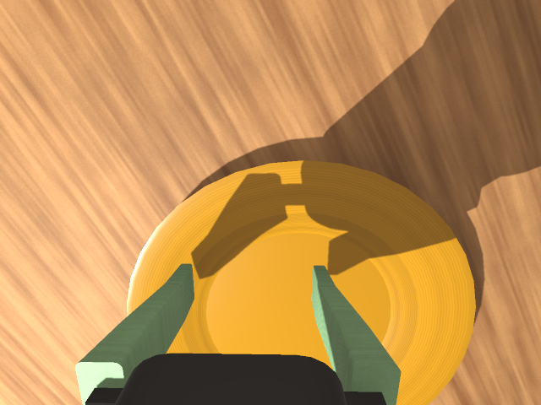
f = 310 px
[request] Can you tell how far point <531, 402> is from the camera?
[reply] 20.6 centimeters
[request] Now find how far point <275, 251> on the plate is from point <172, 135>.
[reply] 8.1 centimeters
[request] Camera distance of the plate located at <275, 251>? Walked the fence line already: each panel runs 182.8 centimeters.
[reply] 17 centimeters
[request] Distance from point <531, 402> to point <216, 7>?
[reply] 30.2 centimeters
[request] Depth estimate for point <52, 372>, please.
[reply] 20.2 centimeters
